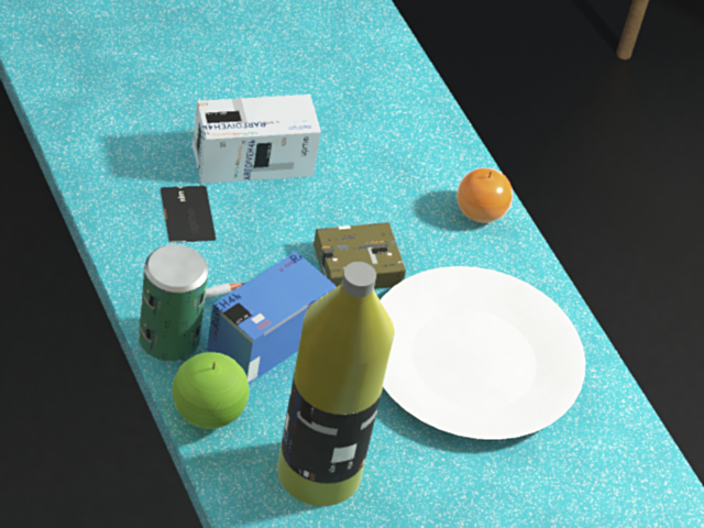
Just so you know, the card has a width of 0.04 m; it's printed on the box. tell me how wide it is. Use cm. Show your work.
Actual size ~ 4.0 cm (as stated)
So the width is 4.0 cm.
